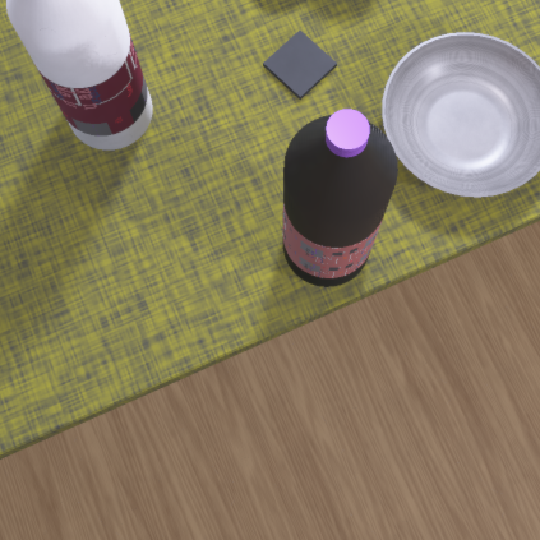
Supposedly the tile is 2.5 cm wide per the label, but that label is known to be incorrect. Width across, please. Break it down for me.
Distance ≈ 99.0 cm
Endpoints: (282, 46), (318, 82)
Apparent size = √((318 - 282)² + (82 - 46)²) = 51 px
Focal length ≈ 930 px
Physical size = distance × apparent size / focal length = 99.0 × 51 / 930 = 5.4 cm
